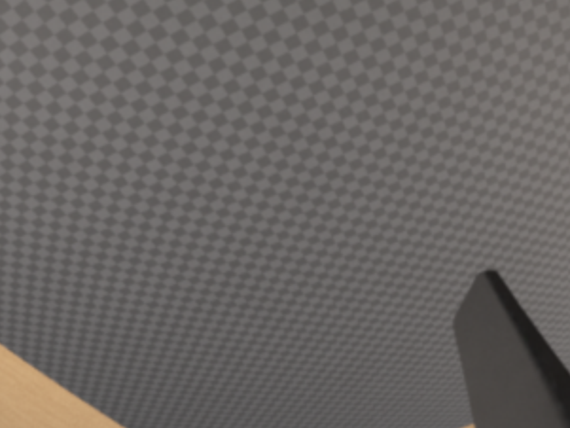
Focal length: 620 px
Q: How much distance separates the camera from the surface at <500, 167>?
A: 507 millimetres
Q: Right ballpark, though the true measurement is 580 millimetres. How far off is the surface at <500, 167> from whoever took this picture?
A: 580 millimetres
